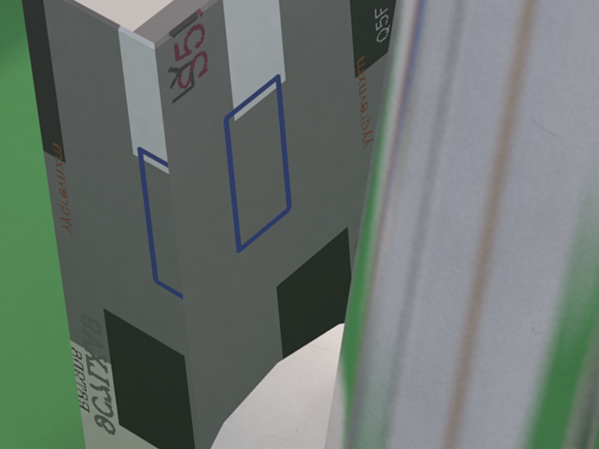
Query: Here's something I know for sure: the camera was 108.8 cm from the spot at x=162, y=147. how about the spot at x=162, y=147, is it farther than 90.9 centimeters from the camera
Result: Yes.
